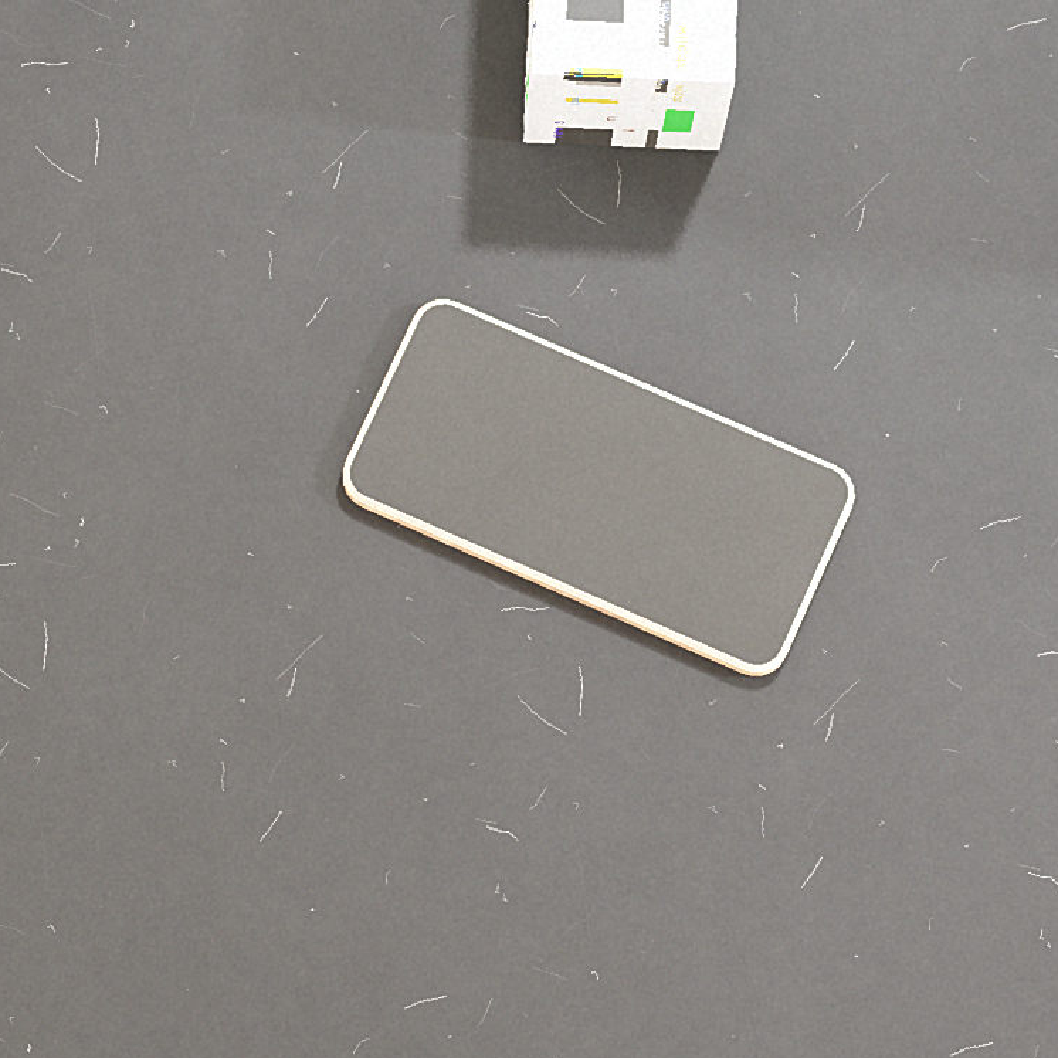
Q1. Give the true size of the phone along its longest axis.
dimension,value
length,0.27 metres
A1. 0.27 metres end to end.

